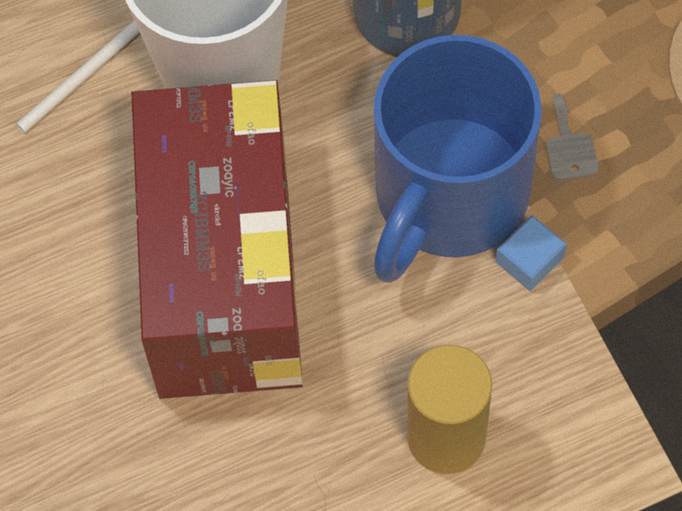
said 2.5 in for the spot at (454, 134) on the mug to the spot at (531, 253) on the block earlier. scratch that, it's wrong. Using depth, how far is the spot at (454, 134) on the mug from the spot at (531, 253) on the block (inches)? About 3.1 in.
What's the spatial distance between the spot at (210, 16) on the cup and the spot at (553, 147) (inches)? About 6.9 in.
